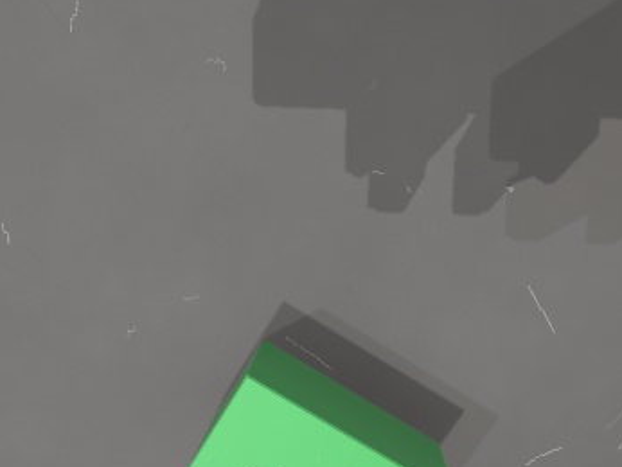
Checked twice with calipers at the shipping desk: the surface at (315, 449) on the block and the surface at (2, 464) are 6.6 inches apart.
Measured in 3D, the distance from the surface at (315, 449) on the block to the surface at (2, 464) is 6.6 inches.
